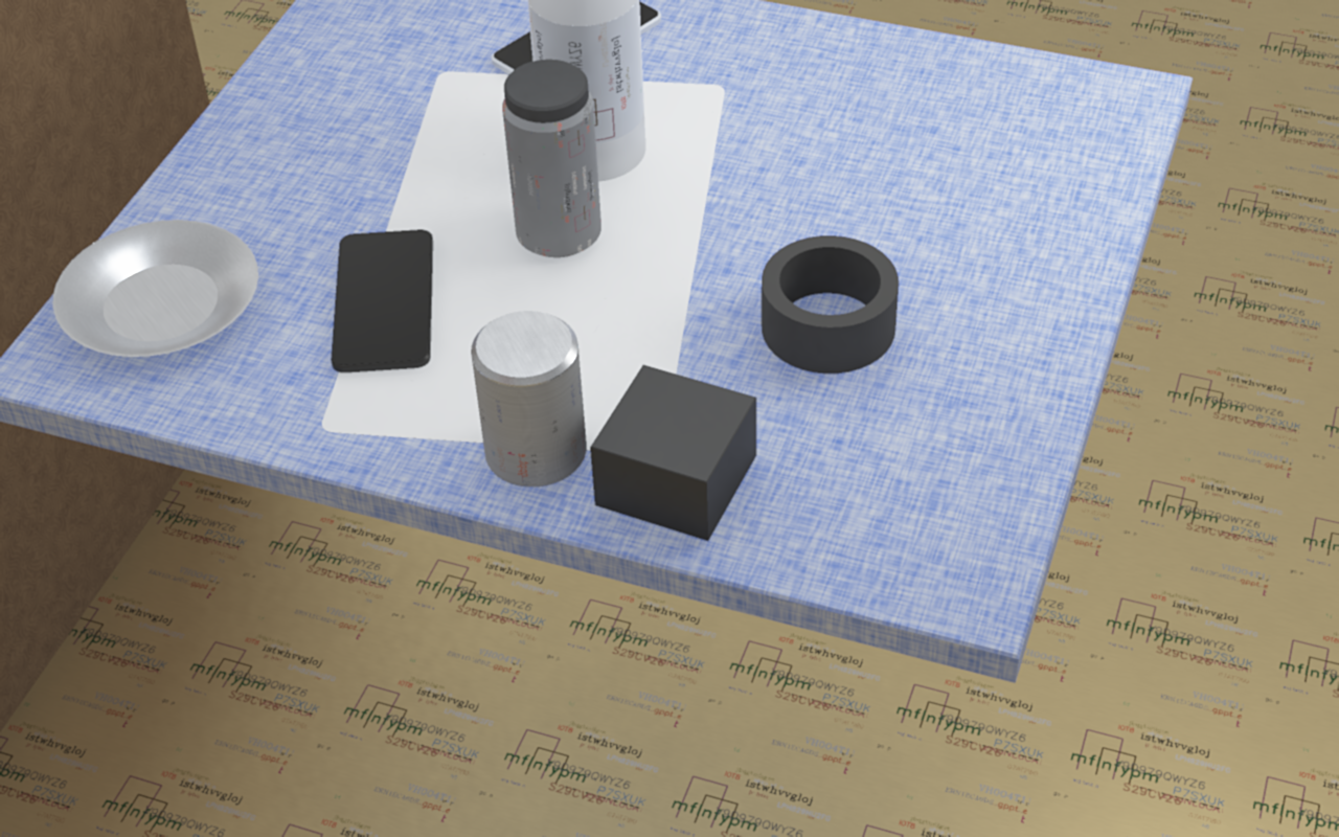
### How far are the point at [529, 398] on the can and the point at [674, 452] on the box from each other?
approximately 11 cm

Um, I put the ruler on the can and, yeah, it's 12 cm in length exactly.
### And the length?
12 cm

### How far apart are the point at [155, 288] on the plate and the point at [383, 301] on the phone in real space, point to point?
approximately 18 cm

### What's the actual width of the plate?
approximately 15 cm

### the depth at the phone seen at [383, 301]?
approximately 154 cm

